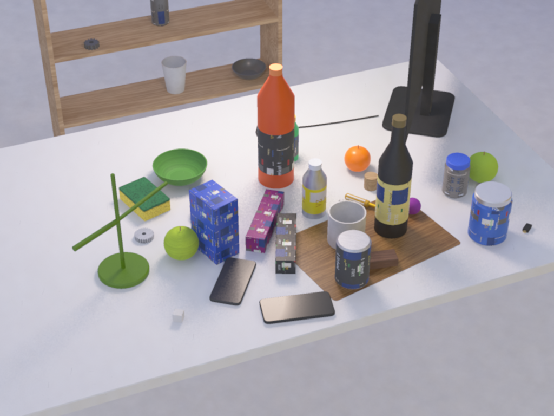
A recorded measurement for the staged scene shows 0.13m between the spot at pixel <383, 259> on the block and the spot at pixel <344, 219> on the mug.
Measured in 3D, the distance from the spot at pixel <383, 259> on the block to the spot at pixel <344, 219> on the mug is 0.13m.
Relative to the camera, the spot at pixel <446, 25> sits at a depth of 3.92m.
